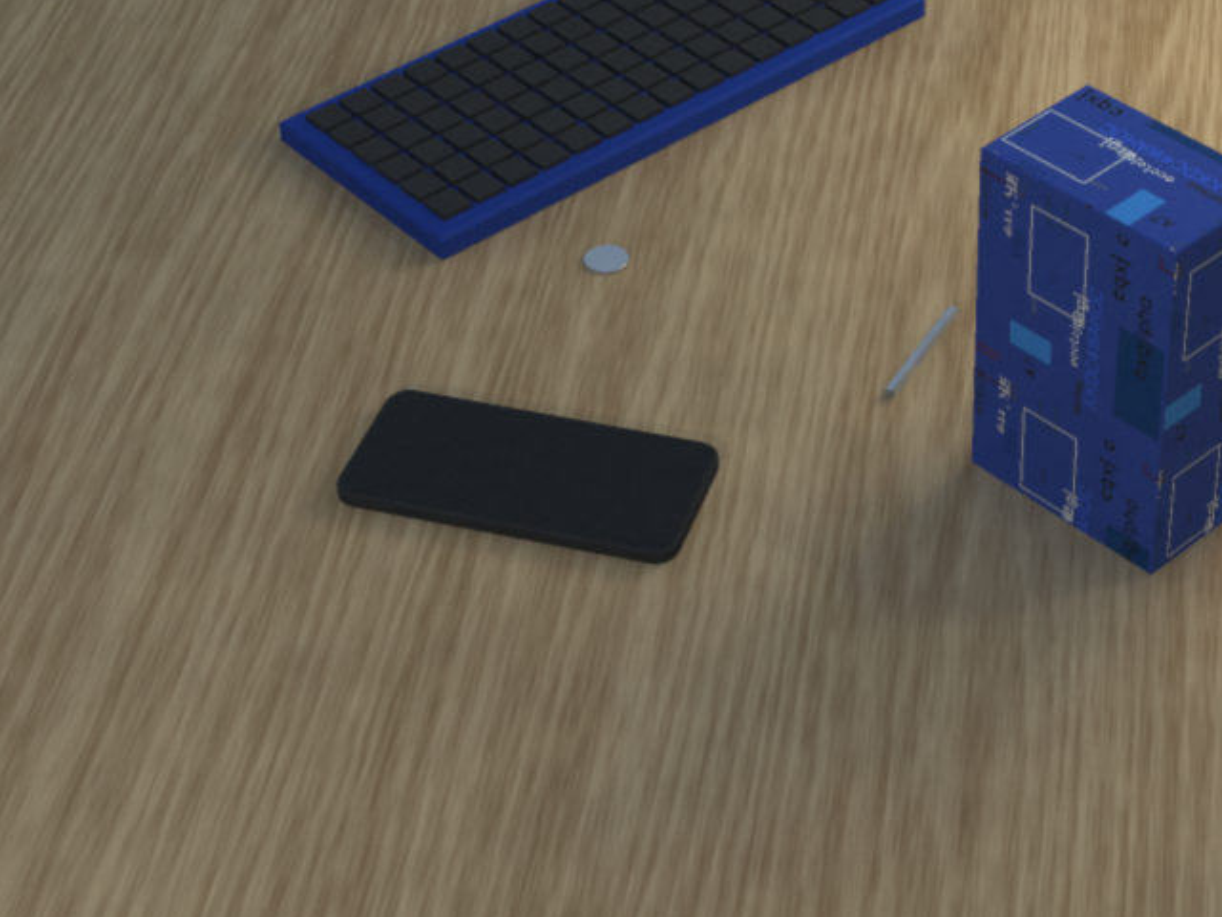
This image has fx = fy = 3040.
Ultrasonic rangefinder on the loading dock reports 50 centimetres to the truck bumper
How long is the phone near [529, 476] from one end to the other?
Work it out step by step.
Depth ≈ 124.6 cm
Opposite edges: (362, 442), (699, 507)
Size in pixels = sqrt((699 - 362)^2 + (507 - 442)^2) = 343 px
Actual size = depth * size in pixels / focal length = 124.6 * 343 / 3040 = 14.1 cm
